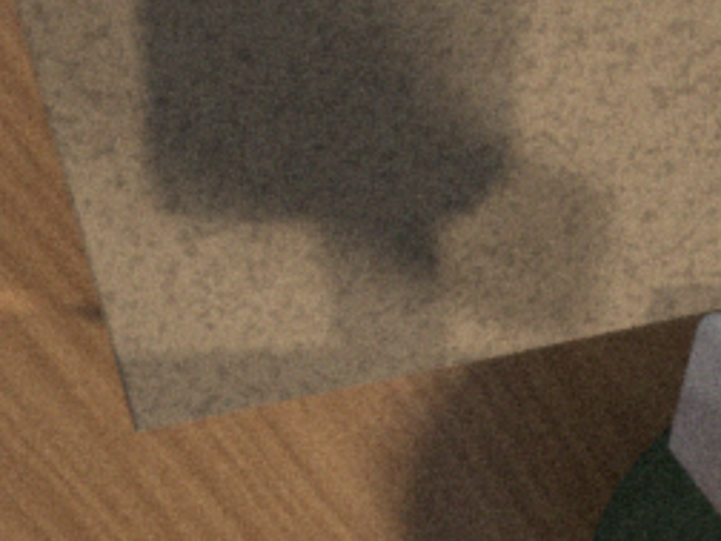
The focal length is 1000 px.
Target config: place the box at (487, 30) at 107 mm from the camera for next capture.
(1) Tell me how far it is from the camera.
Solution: 125 mm
